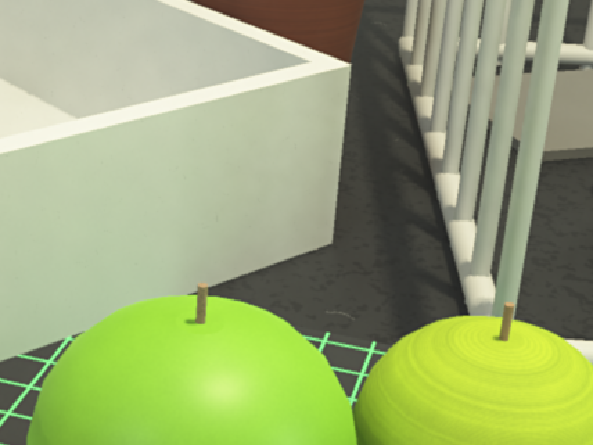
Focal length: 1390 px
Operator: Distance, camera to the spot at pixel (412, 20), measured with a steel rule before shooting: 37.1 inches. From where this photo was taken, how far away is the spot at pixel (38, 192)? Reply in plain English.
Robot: The camera is 21.4 inches from the spot at pixel (38, 192).
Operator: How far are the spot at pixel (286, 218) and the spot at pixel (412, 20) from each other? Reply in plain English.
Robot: It comes to 12.8 inches.
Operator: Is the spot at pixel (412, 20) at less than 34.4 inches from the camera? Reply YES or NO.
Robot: NO
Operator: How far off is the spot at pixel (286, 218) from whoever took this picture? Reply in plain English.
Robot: 25.8 inches.
